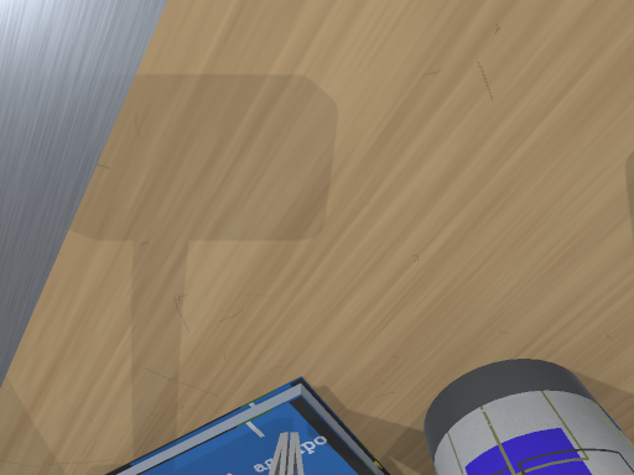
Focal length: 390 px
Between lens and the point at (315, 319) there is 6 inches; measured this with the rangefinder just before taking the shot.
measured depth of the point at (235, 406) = 7 inches
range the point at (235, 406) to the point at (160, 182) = 4 inches
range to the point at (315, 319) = 6 inches
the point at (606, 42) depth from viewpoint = 4 inches
